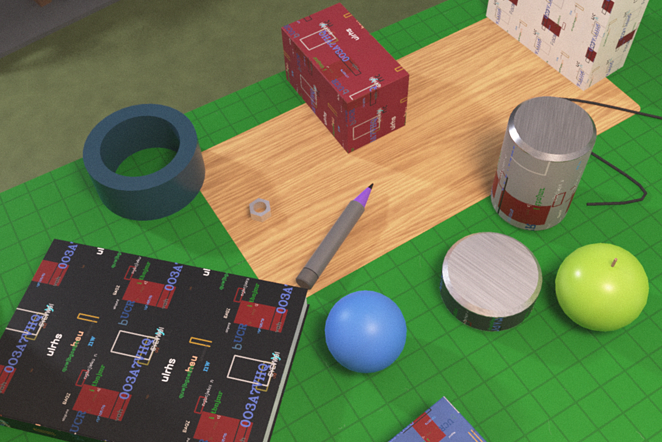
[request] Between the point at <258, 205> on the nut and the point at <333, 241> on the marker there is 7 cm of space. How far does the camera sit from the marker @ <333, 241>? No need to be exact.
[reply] In camera coordinates, the marker @ <333, 241> has a depth of 54 cm.
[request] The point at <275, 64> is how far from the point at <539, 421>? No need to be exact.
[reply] The point at <539, 421> and the point at <275, 64> are 132 cm apart.
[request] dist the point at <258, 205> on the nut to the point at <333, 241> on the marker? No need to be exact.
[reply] Taking depth into account, the point at <258, 205> on the nut and the point at <333, 241> on the marker are 7 cm apart.
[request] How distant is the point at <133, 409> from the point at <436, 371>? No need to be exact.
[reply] The direct distance between the point at <436, 371> and the point at <133, 409> works out to 20 cm.
